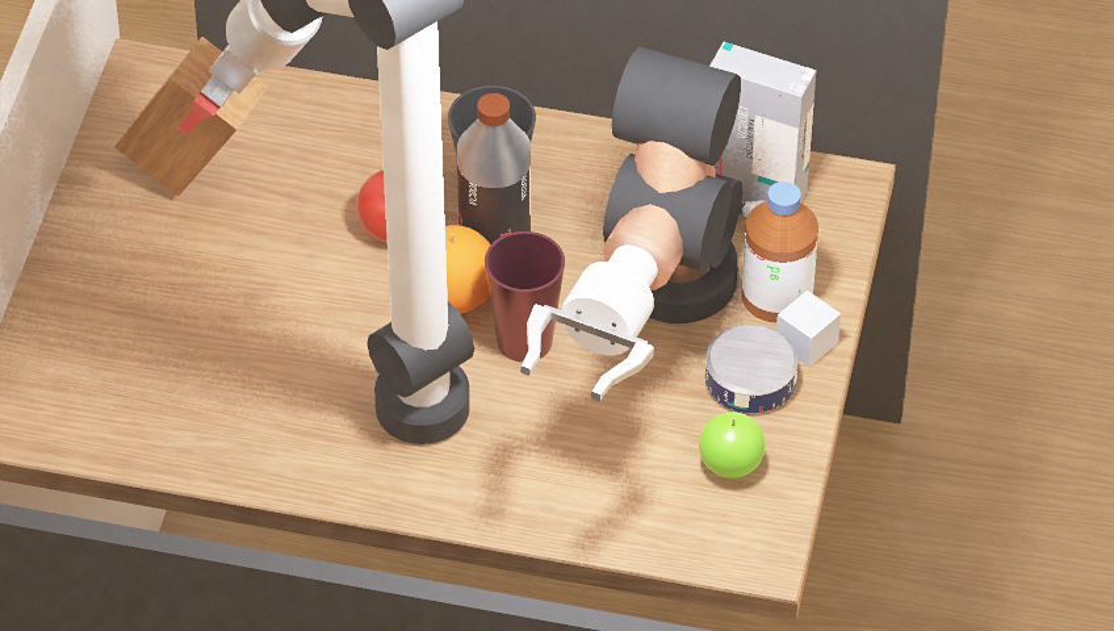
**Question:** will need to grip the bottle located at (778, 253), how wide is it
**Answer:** about 0.07 m

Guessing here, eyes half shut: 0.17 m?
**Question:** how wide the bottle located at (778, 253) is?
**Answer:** about 0.07 m

